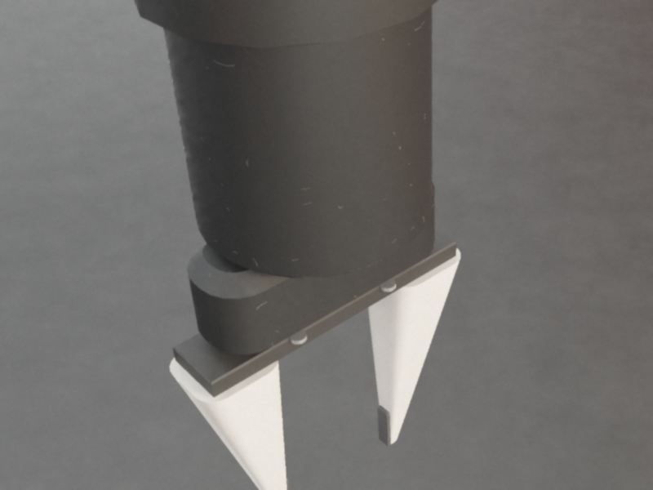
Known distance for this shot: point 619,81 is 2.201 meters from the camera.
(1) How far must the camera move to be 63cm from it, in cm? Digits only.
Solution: 157.1
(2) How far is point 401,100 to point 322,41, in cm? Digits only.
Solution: 4.6
